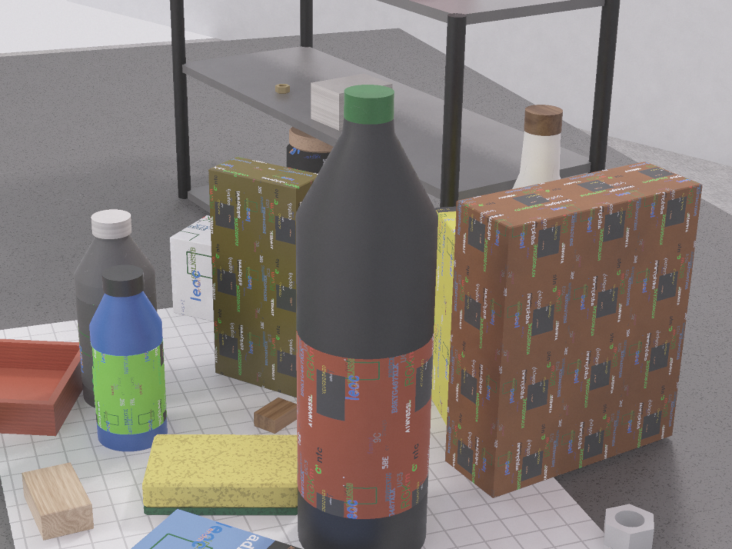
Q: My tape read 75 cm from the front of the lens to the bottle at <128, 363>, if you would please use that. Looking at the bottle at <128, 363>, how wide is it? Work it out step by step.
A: Depth = 75.0 cm (your figure)
Edges: (92, 360), (163, 355)
Apparent size = √((163 − 92)² + (360 − 355)²) = 71 px
Focal length ≈ 1340 px
Actual size = depth × apparent size ÷ focal length = 75.0 × 71 ÷ 1340 = 4.0 cm
